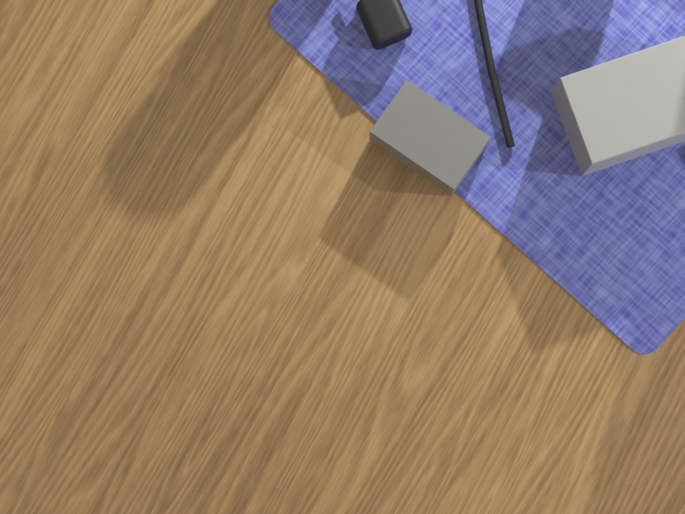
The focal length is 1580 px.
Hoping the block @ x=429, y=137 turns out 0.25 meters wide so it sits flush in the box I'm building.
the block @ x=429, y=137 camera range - 1.22 meters
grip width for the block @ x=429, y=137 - 0.05 meters
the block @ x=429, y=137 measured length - 0.08 meters
